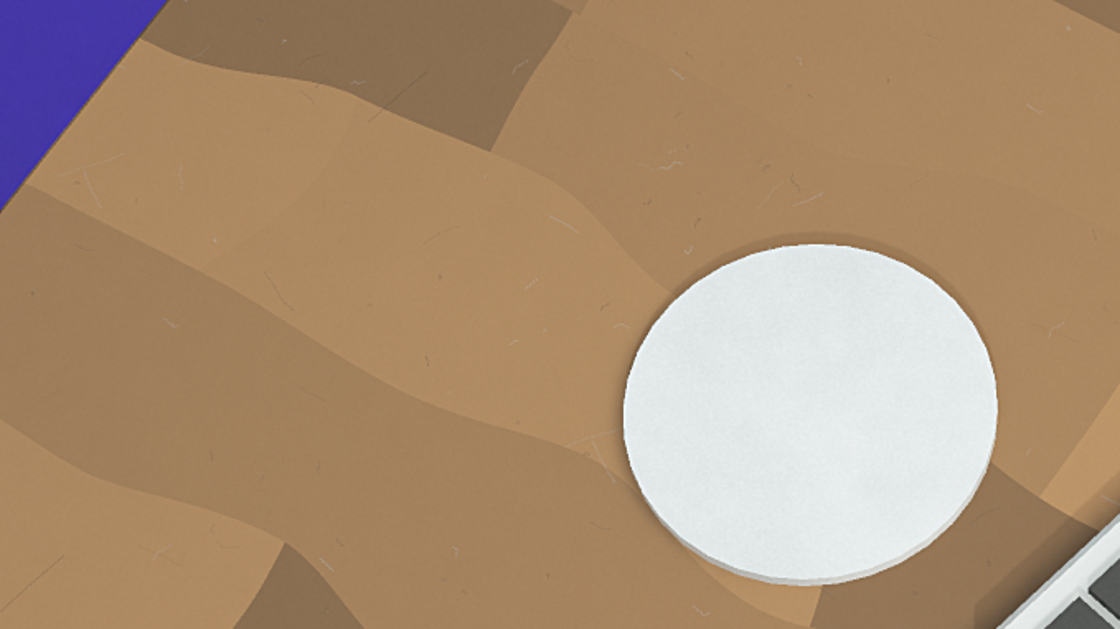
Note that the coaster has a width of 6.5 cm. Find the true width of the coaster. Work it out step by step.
Real size = 6.5 cm (given)
So the width is 6.5 cm.
